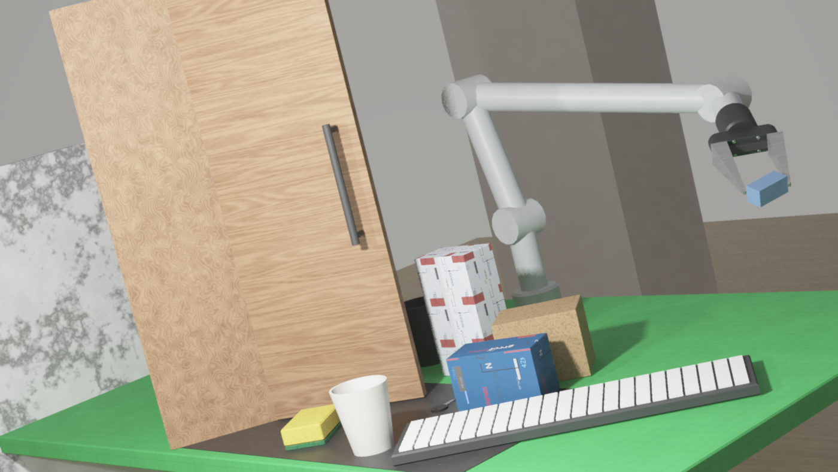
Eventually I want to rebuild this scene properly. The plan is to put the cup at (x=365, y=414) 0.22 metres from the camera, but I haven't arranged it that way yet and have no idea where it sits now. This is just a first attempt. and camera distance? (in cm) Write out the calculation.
Actual size ≈ 6.1 cm
Edge pixels: (341, 422), (389, 410)
Size in pixels = √((389 − 341)² + (422 − 410)²) = 49 px
Focal length ≈ 1580 px
Distance from the camera = focal length × actual size ÷ size in pixels = 1580 × 6.1 ÷ 49 = 196.7 cm
